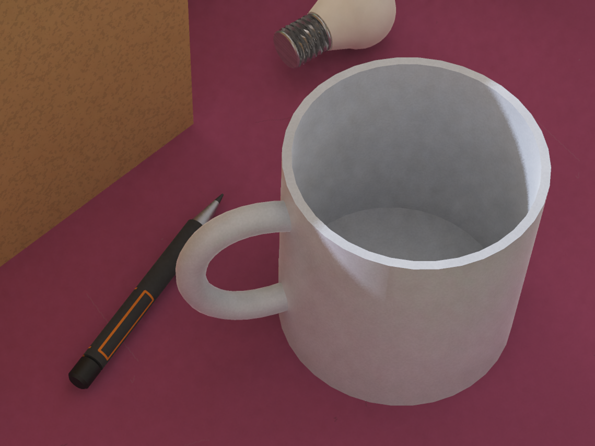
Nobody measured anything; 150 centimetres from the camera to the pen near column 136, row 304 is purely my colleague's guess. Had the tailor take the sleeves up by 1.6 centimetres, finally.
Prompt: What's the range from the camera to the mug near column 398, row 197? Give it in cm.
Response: Around 55.6 centimetres

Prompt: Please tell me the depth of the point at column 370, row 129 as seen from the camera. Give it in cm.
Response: Around 52.1 centimetres

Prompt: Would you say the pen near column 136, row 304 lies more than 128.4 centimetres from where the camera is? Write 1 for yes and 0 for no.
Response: 0

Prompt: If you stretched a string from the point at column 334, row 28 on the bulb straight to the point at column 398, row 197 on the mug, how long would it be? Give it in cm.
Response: Around 7.8 centimetres

